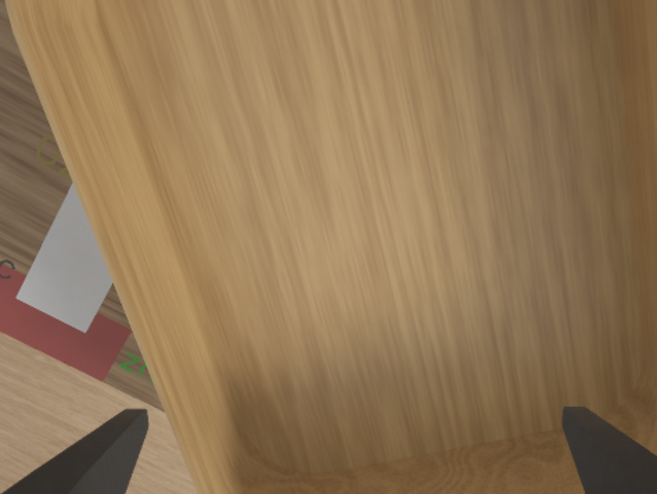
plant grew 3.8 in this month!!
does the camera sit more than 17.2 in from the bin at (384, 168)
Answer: No
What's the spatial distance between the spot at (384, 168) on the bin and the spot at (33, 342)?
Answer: 7.8 in
